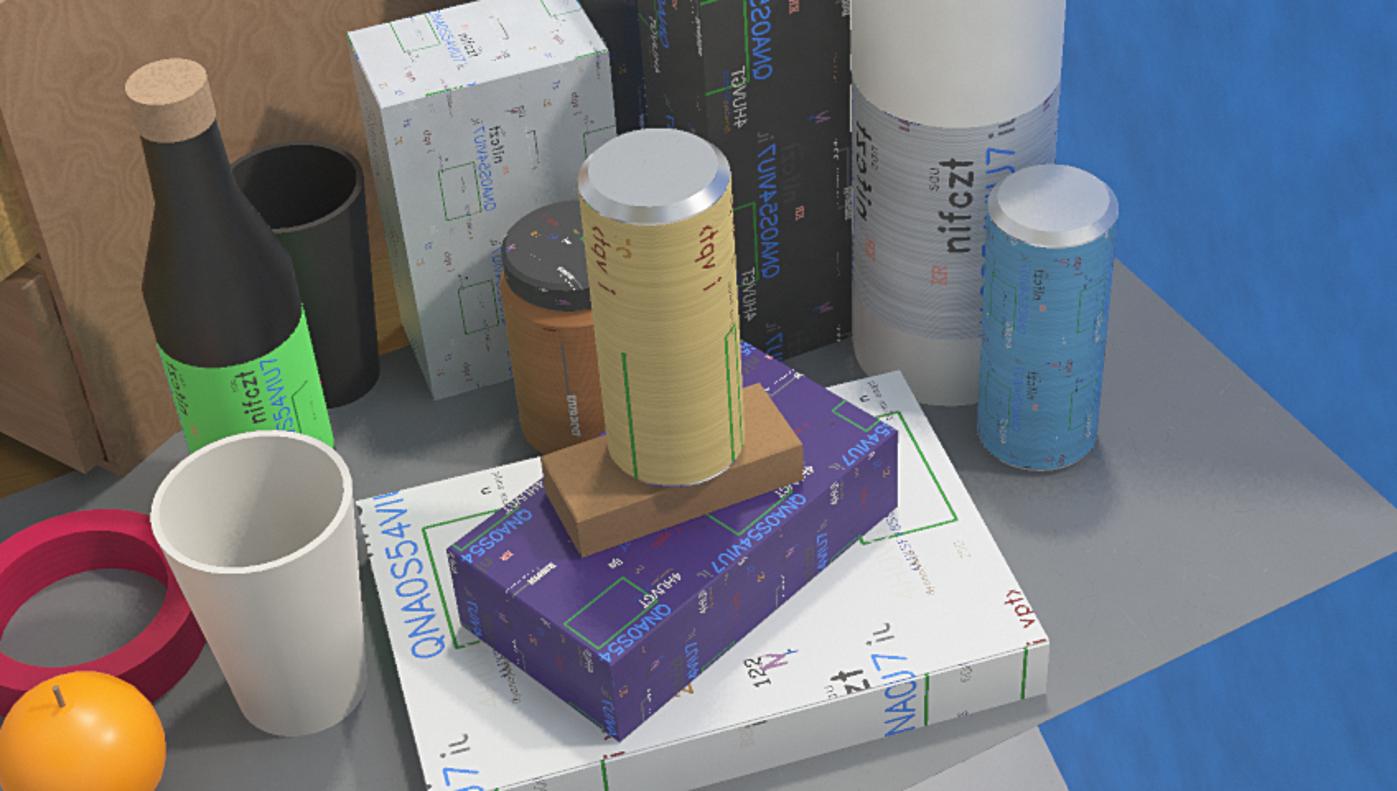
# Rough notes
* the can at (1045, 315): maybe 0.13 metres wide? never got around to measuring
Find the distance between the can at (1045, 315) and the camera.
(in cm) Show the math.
Physical size ≈ 5.2 cm
Endpoints: (983, 314), (1108, 321)
Size in pixels = √((1108 − 983)² + (321 − 314)²) = 125 px
Focal length ≈ 2170 px
Depth = focal length × physical size ÷ size in pixels = 2170 × 5.2 ÷ 125 = 90.3 cm
